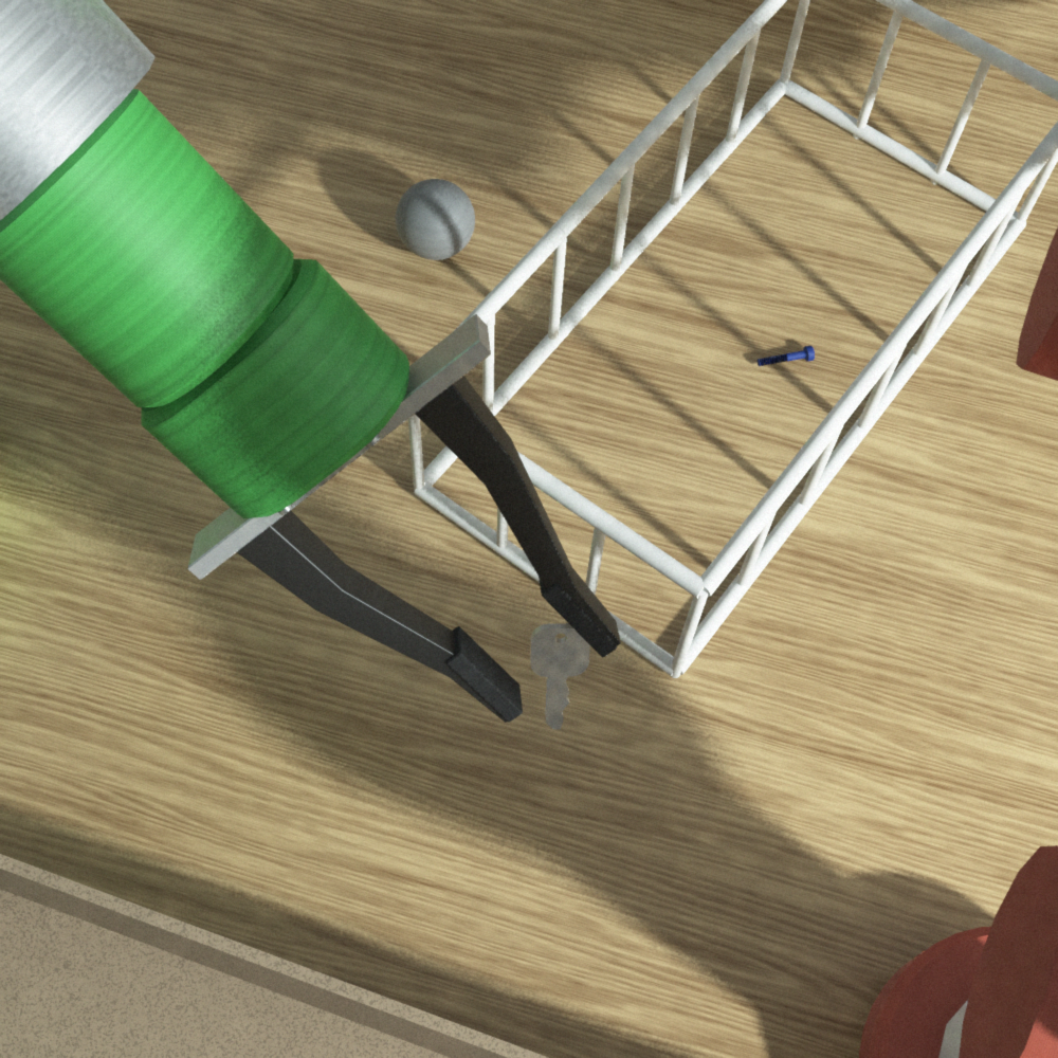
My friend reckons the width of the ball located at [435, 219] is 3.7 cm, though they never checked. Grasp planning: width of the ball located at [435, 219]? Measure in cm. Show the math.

Distance: about 73.8 cm
Endpoints: (396, 219), (474, 219)
Apparent size = 474 - 396 = 78 px
Focal length: about 1500 px
Real size = distance * apparent size / focal length = 73.8 * 78 / 1500 = 3.8 cm
